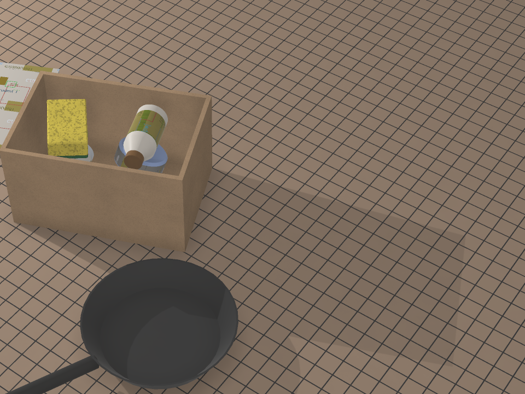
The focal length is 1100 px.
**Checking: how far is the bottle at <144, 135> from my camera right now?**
5.8 feet

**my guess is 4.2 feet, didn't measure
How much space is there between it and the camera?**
5.8 feet

